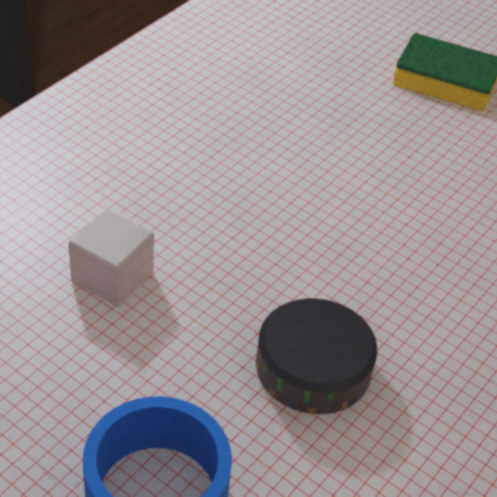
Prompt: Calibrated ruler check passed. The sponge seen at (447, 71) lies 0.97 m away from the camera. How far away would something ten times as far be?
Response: That comes to 9.7 m.

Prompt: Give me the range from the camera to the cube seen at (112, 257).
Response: Depth: 0.755 m.

